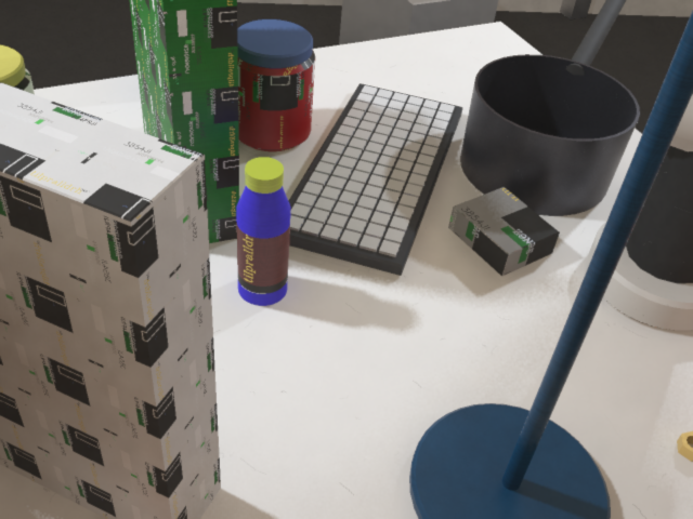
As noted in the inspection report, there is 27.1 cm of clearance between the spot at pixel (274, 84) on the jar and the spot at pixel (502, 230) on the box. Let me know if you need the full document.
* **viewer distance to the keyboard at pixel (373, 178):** 79.1 cm
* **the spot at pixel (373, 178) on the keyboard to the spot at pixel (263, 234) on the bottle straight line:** 21 cm
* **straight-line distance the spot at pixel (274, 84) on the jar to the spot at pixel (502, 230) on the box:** 27.1 cm
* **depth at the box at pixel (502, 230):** 72.8 cm
